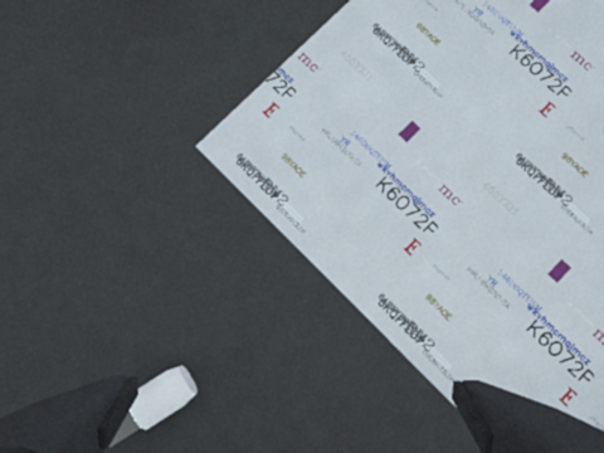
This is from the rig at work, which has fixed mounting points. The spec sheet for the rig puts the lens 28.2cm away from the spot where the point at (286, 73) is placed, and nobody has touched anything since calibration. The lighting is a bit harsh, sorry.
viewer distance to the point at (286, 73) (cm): 28.2
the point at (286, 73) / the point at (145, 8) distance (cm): 9.8
